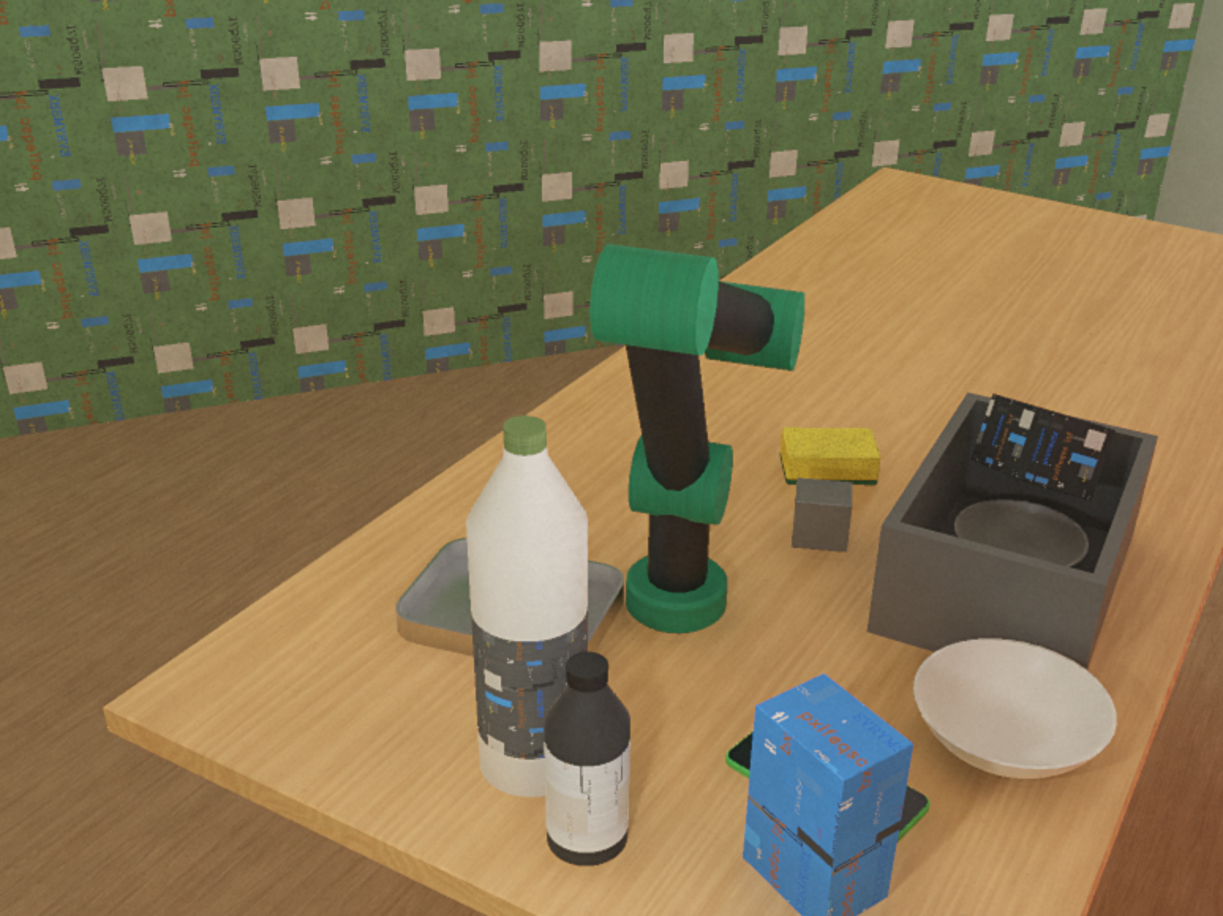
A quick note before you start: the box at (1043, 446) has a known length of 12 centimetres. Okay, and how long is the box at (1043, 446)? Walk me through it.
Real size = 12.0 cm (from the question)
No estimate is needed, so the answer is 12.0 cm.
